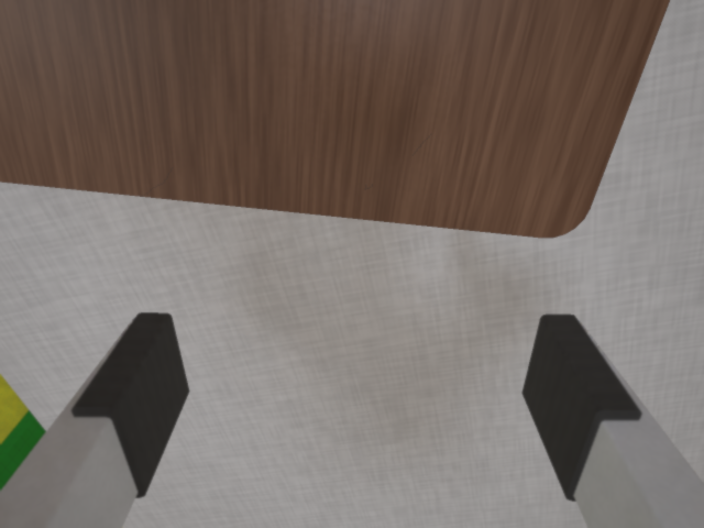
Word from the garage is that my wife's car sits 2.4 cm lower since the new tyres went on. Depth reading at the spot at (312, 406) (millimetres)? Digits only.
261
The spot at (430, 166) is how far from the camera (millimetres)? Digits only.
189
